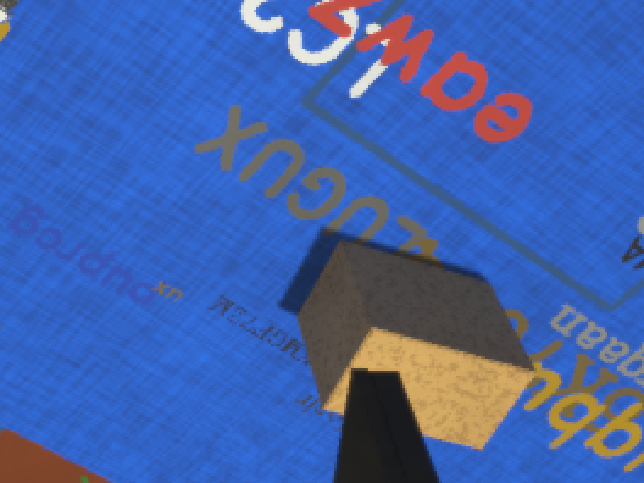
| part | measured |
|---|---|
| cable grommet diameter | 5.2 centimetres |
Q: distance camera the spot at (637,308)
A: The z-distance from the camera to the spot at (637,308) is 47.6 centimetres.
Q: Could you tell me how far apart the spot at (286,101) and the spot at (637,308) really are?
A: The distance from the spot at (286,101) to the spot at (637,308) is 17.1 centimetres.
